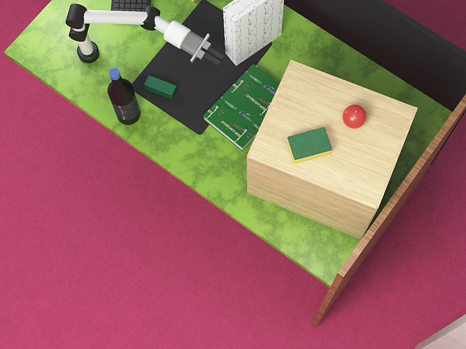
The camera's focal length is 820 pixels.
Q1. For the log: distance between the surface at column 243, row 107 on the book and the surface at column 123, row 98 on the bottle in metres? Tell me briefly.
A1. Just about 0.39 meters.

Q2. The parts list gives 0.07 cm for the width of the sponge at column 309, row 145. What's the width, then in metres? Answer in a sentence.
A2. 0.07 cm can't be right. It looks like about 0.07 meters.

